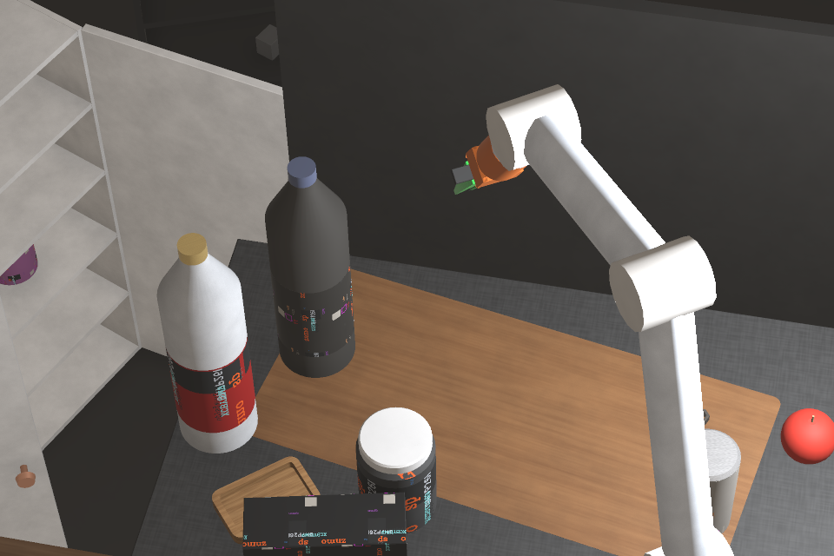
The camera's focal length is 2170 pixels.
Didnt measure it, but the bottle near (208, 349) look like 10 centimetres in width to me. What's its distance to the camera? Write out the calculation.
Real span ~ 8.6 cm
Endpoints: (166, 348), (247, 337)
Span in the image = sqrt((247 - 166)**2 + (348 - 337)**2) = 82 px
Depth = focal length * real span / span in the image = 2170 * 8.6 / 82 = 227.6 cm
